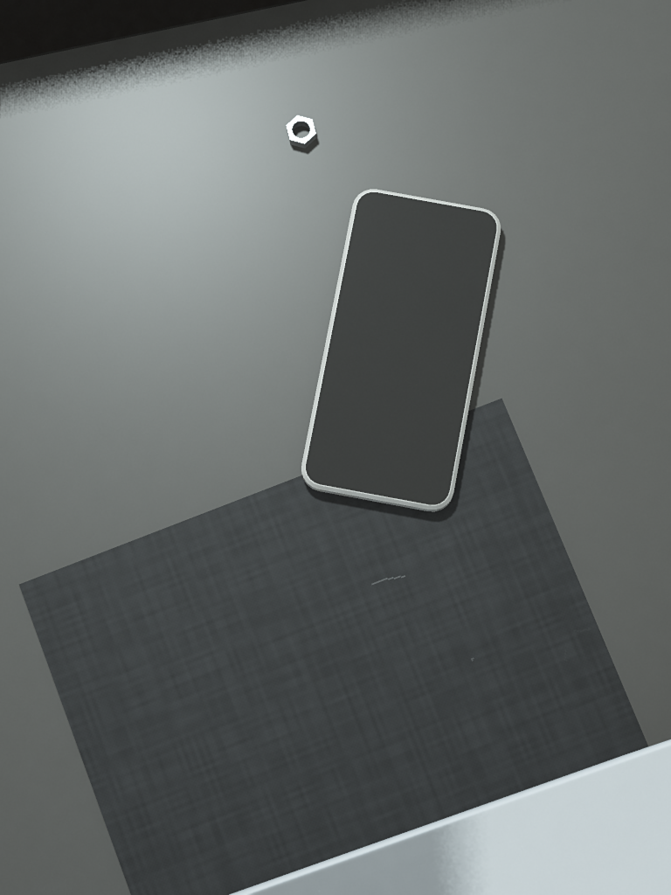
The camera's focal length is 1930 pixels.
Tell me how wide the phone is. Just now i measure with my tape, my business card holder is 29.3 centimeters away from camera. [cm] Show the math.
Depth: about 90.2 cm
Edge pixels: (327, 336), (476, 363)
Size in pixels = sqrt((476 - 327)^2 + (363 - 336)^2) = 151 px
True size = depth * size in pixels / focal length = 90.2 * 151 / 1930 = 7.1 cm
